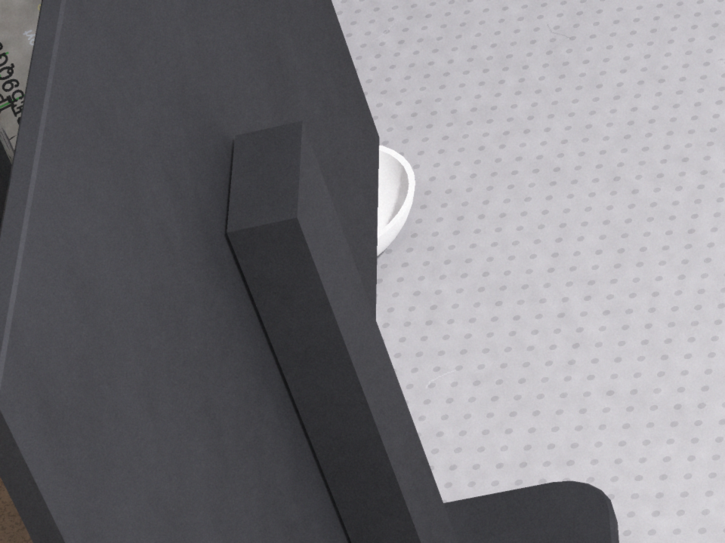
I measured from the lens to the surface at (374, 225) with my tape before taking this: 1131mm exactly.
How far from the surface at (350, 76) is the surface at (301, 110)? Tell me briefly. 111mm
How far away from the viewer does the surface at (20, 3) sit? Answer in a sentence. The depth is 1213mm.
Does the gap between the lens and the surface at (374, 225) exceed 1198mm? no
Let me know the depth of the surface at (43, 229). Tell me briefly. Depth: 698mm.
